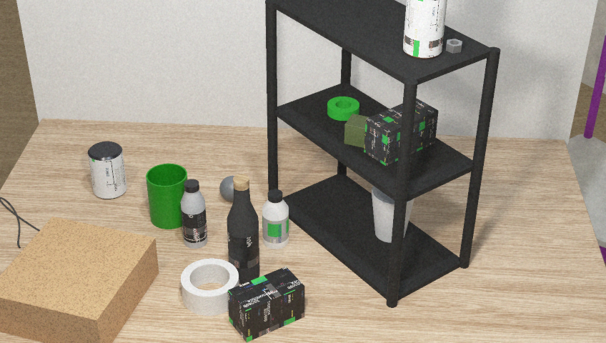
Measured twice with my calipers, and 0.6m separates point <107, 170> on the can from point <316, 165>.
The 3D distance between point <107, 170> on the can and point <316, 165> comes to 0.6m.
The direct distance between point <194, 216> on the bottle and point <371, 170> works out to 0.5m.
